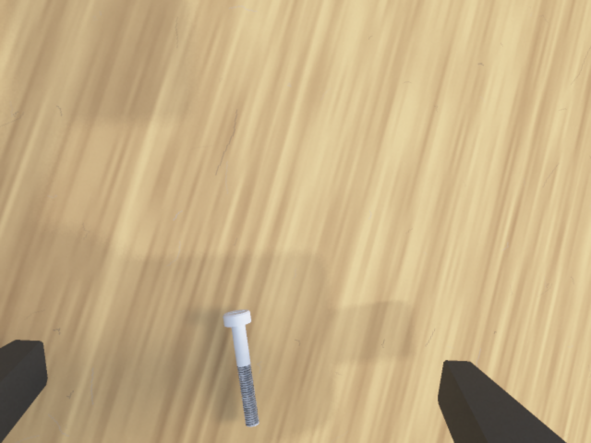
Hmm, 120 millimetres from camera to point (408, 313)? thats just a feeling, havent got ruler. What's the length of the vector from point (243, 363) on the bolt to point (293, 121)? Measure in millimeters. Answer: 72 millimetres
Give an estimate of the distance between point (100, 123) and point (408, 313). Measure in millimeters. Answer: Roughly 107 millimetres in a straight line.
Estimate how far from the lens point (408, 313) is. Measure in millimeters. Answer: About 151 millimetres from the camera.
